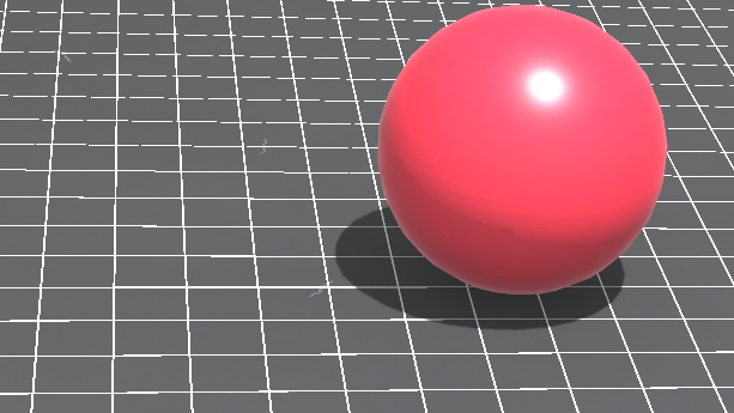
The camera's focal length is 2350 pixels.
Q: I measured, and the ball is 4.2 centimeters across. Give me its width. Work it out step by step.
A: Real span = 4.2 cm (your figure)
So the width is 4.2 cm.
